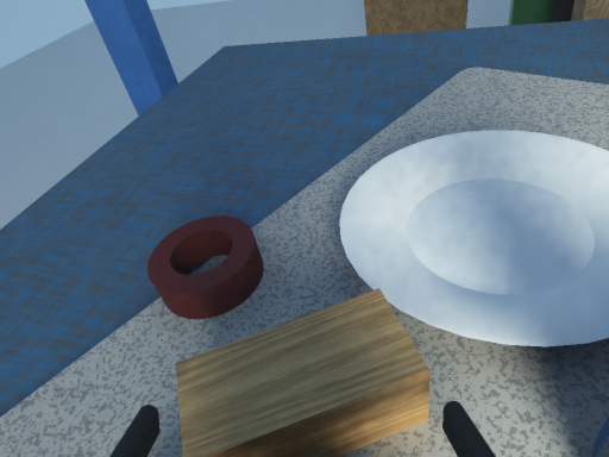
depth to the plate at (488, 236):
20.9 cm
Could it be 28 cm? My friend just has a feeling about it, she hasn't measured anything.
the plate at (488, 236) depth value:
20.9 cm
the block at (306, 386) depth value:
13.5 cm
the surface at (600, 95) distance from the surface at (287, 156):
21.6 cm
